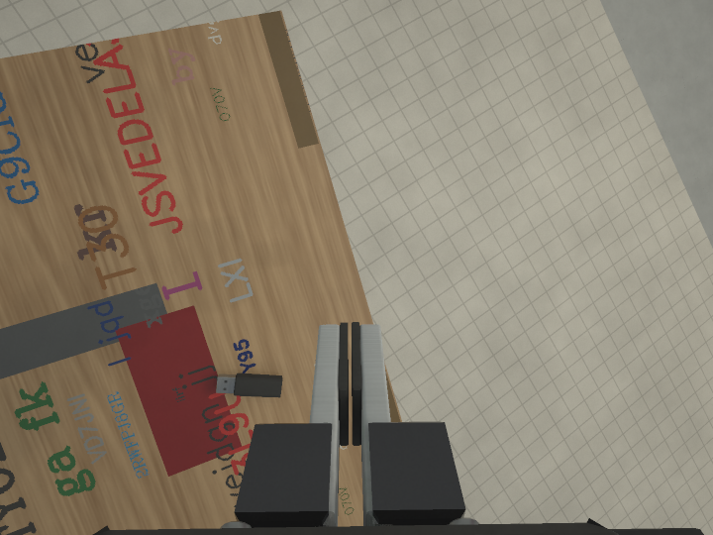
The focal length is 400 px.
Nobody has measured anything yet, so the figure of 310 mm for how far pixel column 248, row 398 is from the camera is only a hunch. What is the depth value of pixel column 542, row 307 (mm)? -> 311
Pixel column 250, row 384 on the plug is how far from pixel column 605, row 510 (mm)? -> 311
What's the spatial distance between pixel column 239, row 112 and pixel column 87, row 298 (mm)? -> 146
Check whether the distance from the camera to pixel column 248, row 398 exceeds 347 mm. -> no
